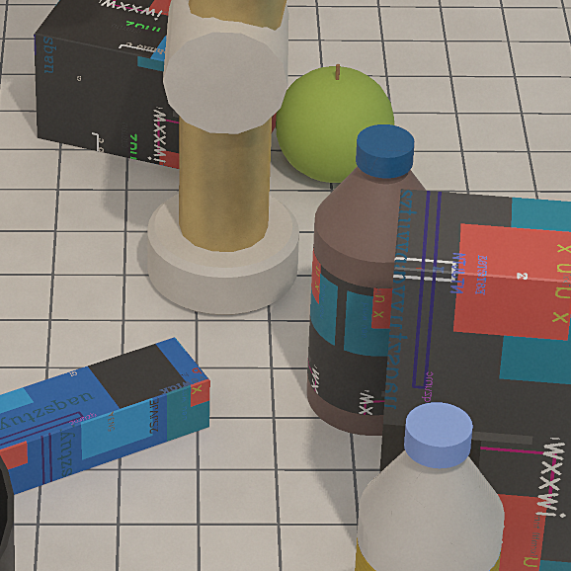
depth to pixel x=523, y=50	1.74 m
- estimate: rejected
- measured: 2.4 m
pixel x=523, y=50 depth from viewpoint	2.4 m
